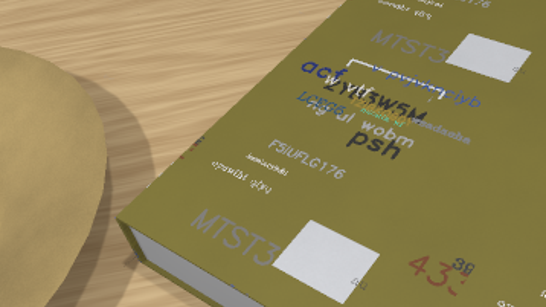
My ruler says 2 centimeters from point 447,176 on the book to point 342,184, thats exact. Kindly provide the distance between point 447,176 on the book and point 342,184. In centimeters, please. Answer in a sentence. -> I get 2 centimeters.
